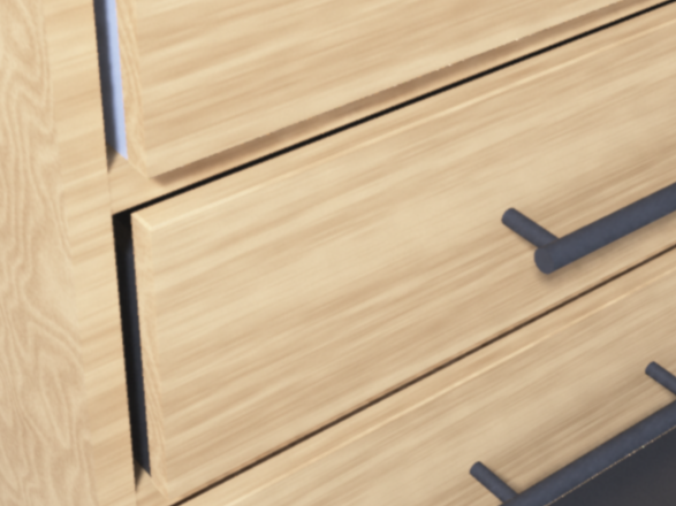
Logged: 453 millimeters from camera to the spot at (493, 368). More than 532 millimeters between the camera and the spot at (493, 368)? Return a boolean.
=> false
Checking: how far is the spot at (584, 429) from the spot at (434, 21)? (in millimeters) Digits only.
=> 222
